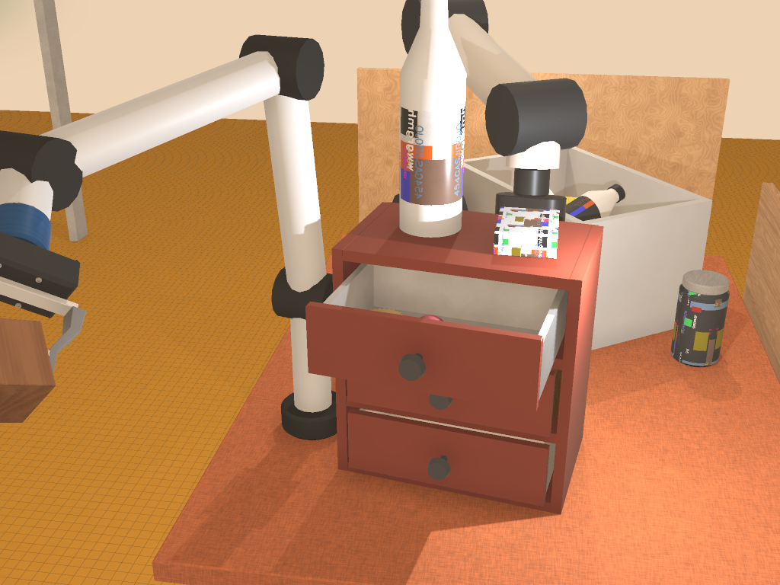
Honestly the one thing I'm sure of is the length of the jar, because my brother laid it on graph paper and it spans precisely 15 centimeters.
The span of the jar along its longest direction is 15 centimeters.
